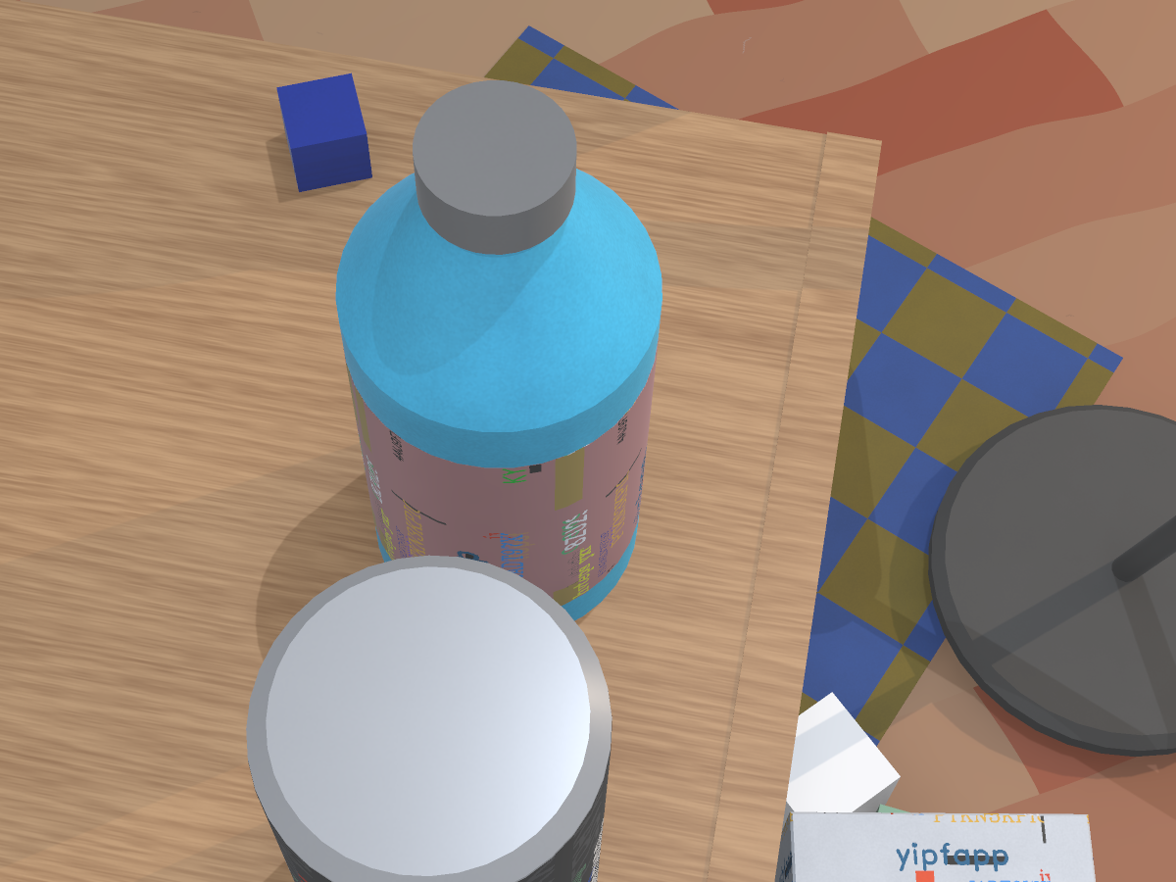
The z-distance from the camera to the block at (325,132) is 53.6cm.
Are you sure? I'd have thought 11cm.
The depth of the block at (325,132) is 53.6cm.
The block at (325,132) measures 2.1cm across.
